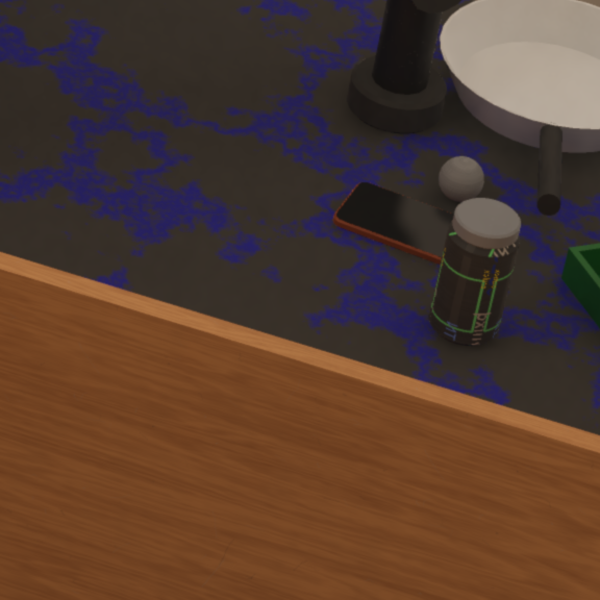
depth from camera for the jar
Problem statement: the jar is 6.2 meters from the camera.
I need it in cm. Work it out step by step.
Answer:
Distance = 620.0 cm (as stated)
So the depth is 620.0 cm.
